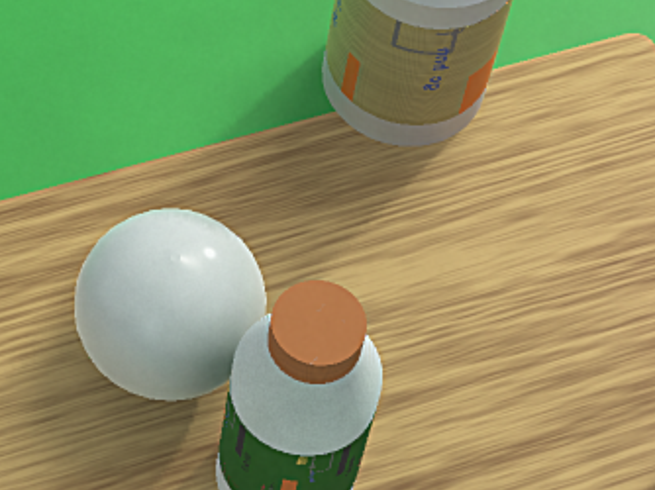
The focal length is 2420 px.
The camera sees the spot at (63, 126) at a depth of 91 cm.
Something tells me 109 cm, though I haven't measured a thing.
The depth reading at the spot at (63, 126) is 91 cm.
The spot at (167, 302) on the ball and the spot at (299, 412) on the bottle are 7 cm apart.
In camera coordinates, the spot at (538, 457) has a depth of 86 cm.
